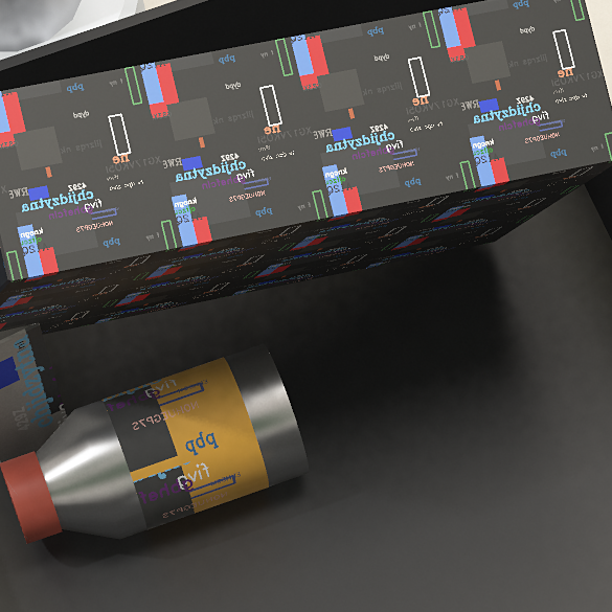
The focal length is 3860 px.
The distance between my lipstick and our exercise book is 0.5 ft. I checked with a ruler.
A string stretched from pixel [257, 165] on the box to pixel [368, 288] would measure 0.6 ft.
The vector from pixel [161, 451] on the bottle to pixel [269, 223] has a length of 0.4 ft.
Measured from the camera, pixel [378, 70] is 4.1 ft away.
